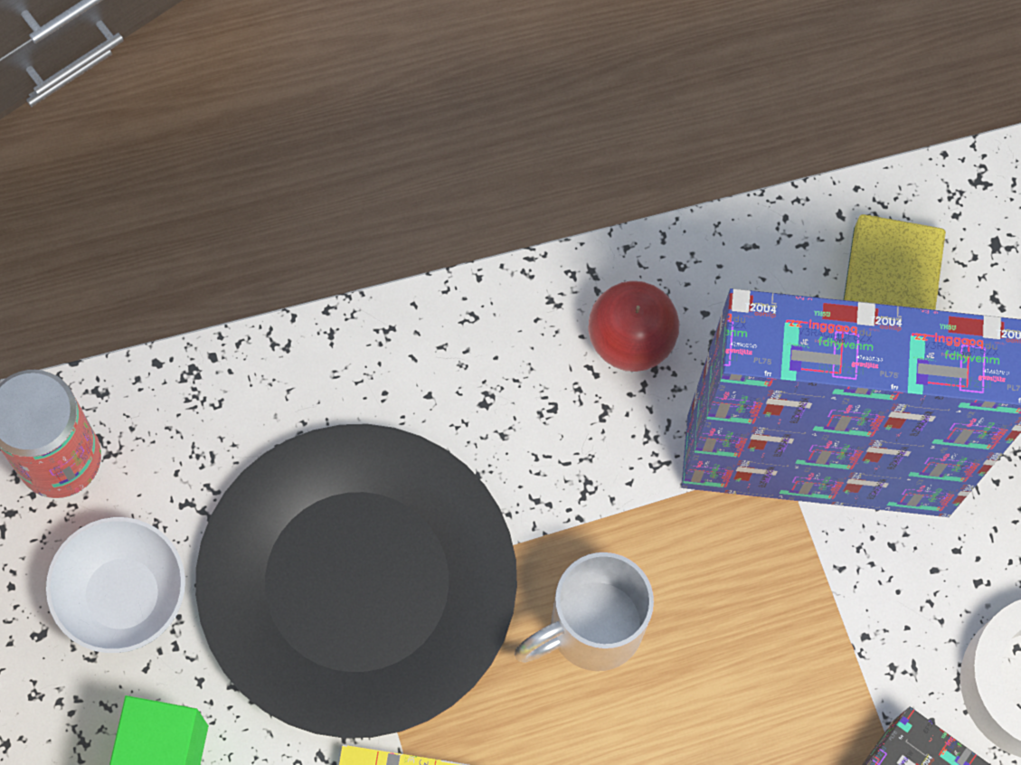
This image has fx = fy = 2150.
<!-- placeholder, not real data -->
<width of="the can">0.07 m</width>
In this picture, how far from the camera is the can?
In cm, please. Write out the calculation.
True span ≈ 6.3 cm
Opposite edges: (7, 458), (80, 409)
Apparent span = √((80 - 7)² + (458 - 409)²) = 88 px
Distance = focal length × true span / apparent span = 2150 × 6.3 / 88 = 153.9 cm
